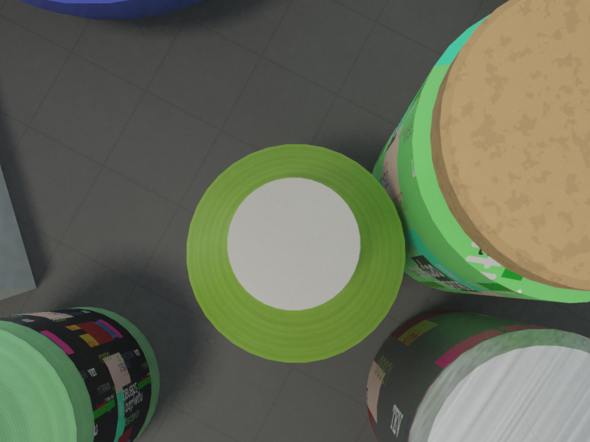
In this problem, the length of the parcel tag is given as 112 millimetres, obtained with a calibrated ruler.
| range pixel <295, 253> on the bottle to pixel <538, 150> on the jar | 61 millimetres. |
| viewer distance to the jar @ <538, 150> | 140 millimetres. |
